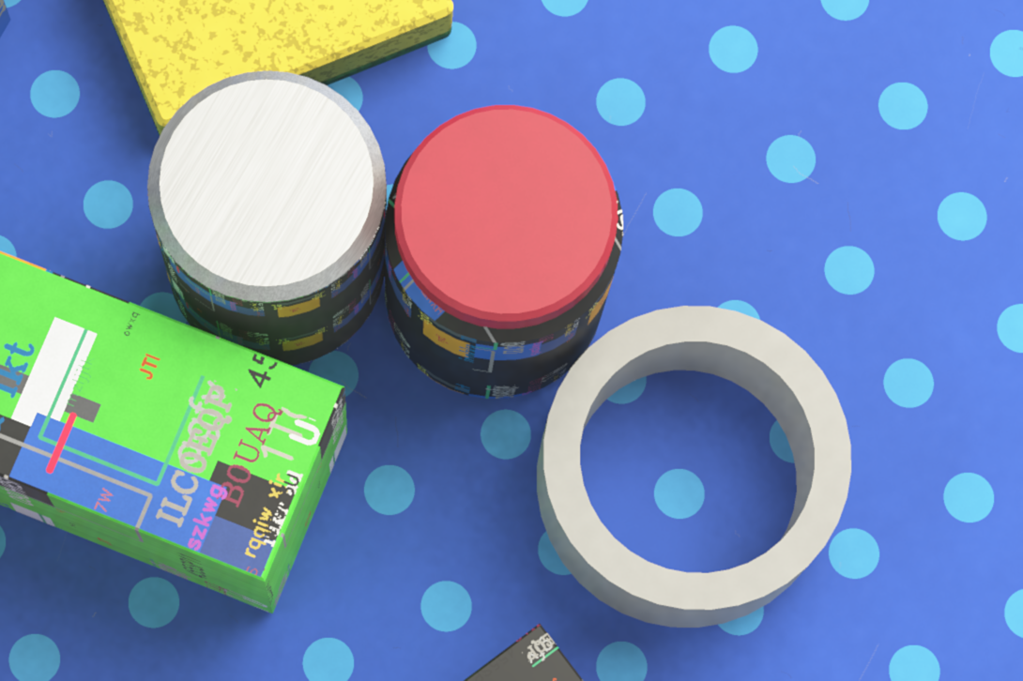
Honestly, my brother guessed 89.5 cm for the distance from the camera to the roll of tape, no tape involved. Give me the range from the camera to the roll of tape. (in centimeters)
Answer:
roughly 110.5 cm
